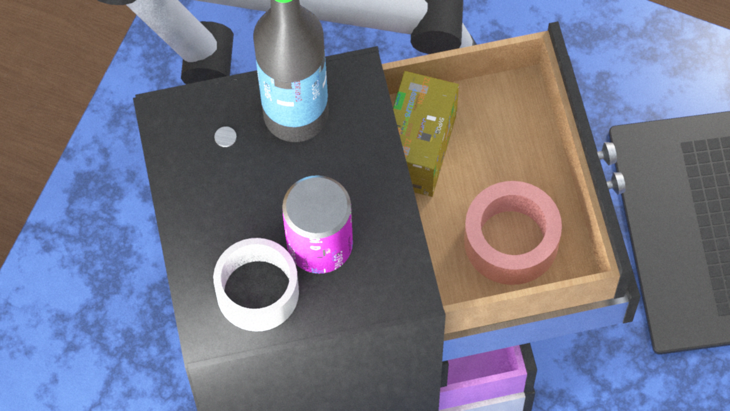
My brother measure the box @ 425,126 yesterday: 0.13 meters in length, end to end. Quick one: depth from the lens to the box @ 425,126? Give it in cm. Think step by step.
Physical span ≈ 13.0 cm (given)
Opposite edges: (409, 172), (433, 77)
Span in pixels = √((433 − 409)² + (172 − 77)²) = 98 px
Focal length ≈ 1980 px
Depth = focal length × physical span / span in pixels = 1980 × 13.0 / 98 = 262.7 cm
